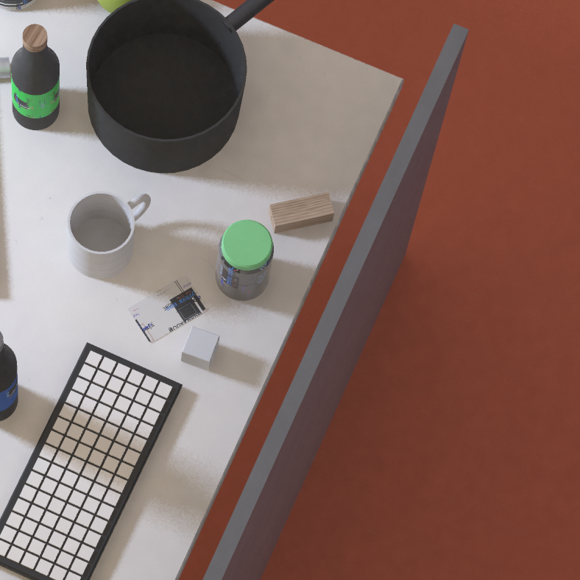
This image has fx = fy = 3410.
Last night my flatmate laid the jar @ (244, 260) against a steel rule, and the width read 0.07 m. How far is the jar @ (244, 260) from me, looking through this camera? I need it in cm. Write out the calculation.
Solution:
Physical size ≈ 7.0 cm, as given
Opposite edges: (217, 256), (271, 263)
Size in pixels = √((271 - 217)² + (263 - 256)²) = 54 px
Depth = focal length · physical size / size in pixels = 3410 · 7.0 / 54 = 442.0 cm
